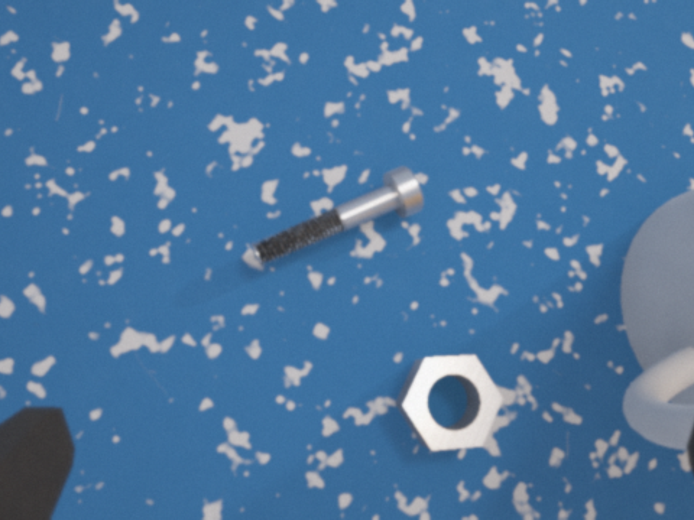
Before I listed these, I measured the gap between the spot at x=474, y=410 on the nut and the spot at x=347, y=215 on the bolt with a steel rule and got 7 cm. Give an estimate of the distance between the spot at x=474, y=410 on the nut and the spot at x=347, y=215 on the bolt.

7 cm.

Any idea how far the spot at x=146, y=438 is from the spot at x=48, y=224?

About 7 cm.

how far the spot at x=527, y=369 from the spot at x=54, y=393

About 14 cm.

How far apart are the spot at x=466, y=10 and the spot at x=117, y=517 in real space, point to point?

About 20 cm.

